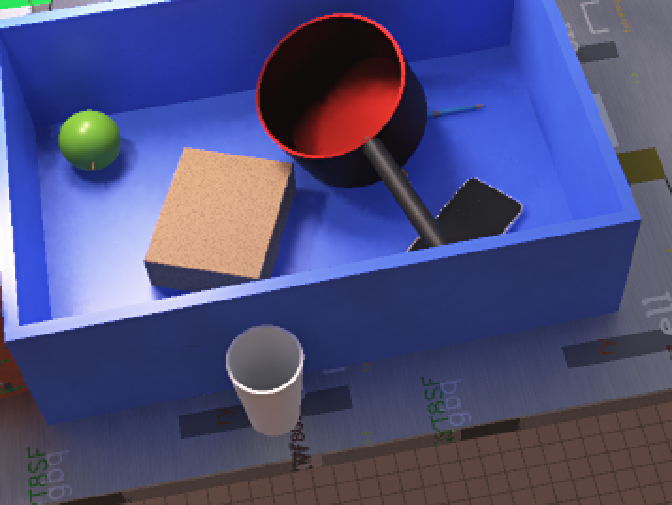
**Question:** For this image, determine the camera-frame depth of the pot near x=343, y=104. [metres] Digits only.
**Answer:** 1.51

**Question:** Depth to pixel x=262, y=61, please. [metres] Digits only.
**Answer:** 1.53

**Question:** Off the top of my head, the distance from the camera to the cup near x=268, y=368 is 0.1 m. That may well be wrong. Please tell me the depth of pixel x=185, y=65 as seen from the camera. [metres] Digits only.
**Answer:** 1.52

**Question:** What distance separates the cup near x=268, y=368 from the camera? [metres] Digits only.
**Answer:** 1.32

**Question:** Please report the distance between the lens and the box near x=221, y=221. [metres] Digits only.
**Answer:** 1.41

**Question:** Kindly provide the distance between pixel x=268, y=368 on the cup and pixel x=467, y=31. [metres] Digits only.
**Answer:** 0.5

